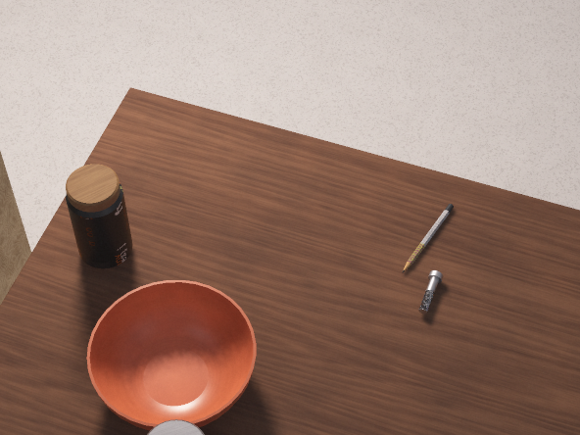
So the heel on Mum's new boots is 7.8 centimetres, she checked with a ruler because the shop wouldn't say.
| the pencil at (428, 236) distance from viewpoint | 131.5 centimetres |
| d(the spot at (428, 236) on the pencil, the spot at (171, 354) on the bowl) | 32.5 centimetres |
